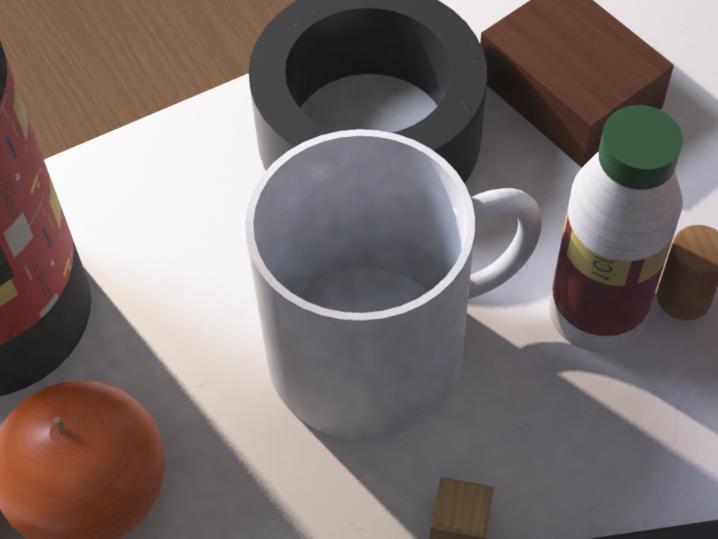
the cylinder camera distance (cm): 56.8
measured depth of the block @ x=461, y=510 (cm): 52.6
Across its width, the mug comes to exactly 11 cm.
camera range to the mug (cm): 64.1
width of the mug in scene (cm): 11
